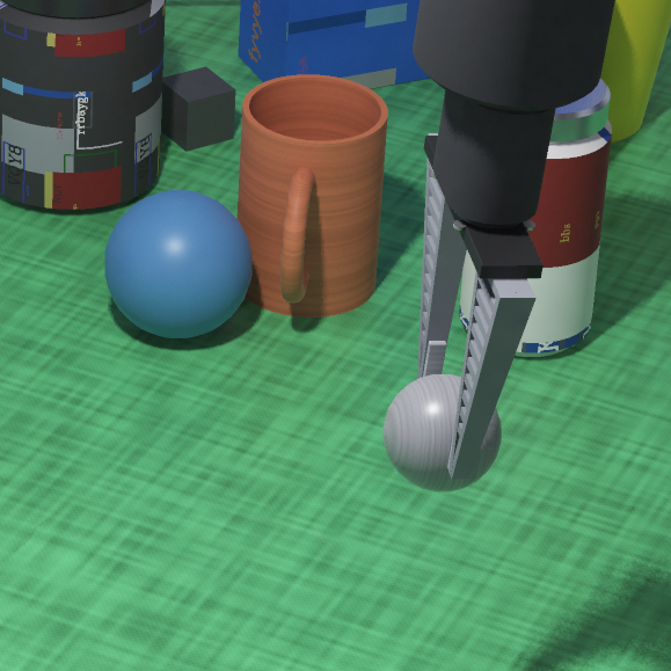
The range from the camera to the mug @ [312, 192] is 1.6 meters.
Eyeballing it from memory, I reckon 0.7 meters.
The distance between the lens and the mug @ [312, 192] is 1.6 meters.
